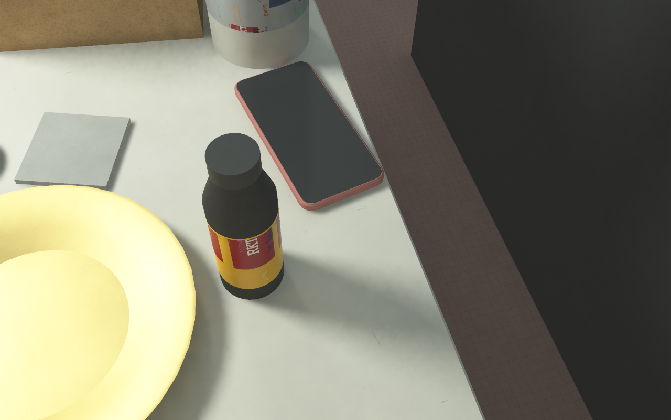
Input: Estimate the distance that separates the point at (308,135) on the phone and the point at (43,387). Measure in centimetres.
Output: approx. 25.8 cm
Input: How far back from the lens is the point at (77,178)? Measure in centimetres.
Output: approx. 50.5 cm
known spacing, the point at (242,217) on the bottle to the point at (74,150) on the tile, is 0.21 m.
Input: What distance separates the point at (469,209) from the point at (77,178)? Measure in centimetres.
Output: approx. 85.9 cm
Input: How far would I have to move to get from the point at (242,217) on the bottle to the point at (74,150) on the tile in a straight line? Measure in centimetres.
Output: 21 cm
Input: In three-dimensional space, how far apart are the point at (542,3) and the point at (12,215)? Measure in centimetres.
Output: approx. 72.4 cm
